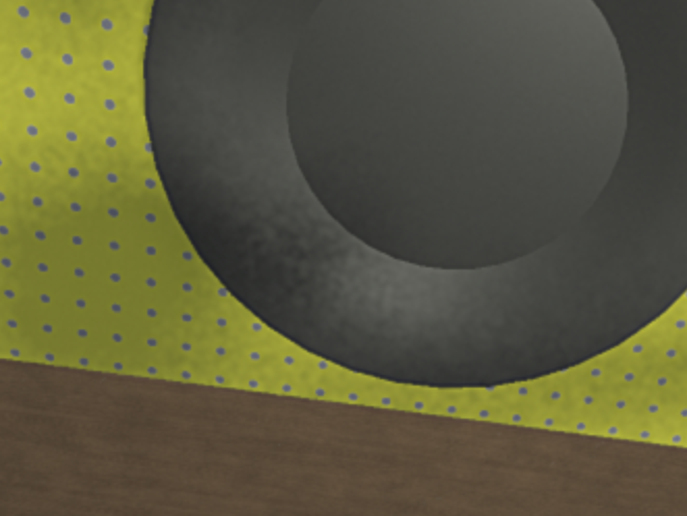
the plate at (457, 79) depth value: 34 centimeters
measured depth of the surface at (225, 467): 151 centimeters
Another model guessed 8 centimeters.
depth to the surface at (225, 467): 151 centimeters
